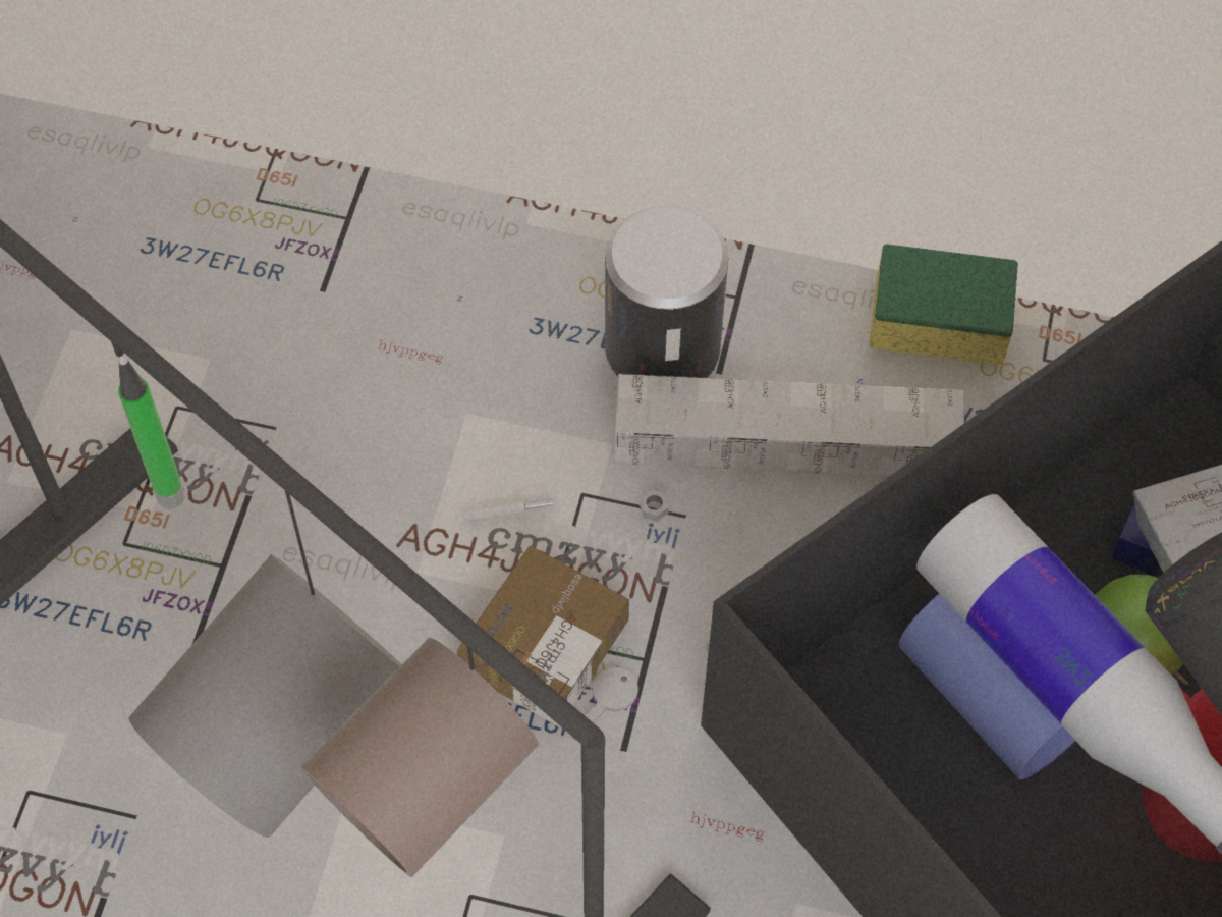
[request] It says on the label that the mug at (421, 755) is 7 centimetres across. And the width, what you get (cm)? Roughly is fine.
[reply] 7 centimetres
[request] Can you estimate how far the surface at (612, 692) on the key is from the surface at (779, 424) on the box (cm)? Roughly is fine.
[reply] 17 centimetres
